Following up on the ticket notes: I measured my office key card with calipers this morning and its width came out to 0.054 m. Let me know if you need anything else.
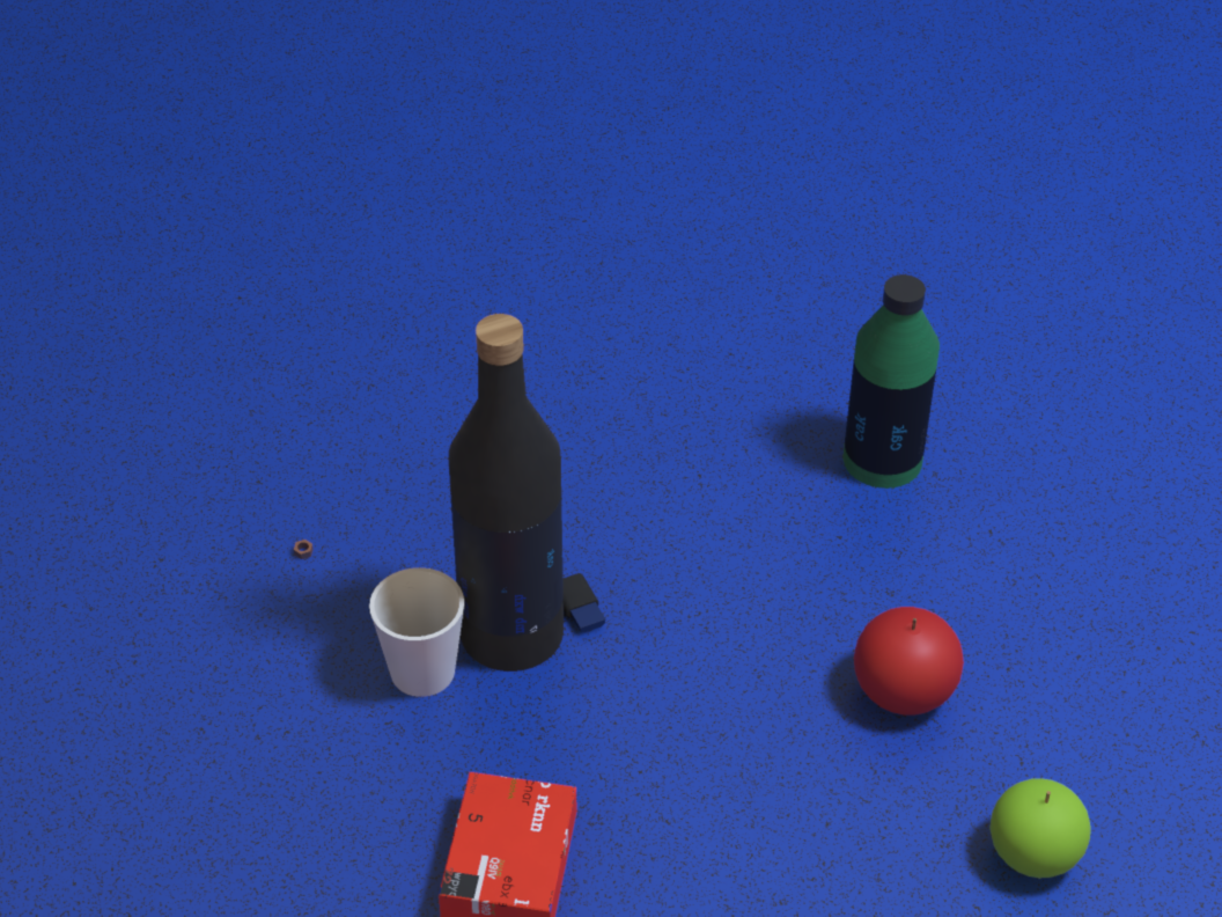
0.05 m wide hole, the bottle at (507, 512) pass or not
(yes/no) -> No
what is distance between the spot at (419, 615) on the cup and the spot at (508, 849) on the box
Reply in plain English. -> It comes to 0.21 m.
